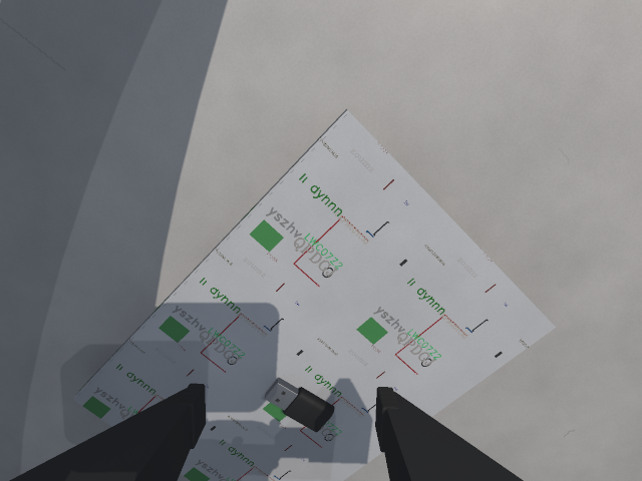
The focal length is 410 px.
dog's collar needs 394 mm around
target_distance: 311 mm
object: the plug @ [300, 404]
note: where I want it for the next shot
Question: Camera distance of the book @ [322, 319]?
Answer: 190 mm

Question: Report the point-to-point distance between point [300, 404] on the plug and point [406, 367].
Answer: 54 mm

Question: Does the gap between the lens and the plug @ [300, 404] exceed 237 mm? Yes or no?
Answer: no

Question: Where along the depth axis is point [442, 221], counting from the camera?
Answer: 173 mm

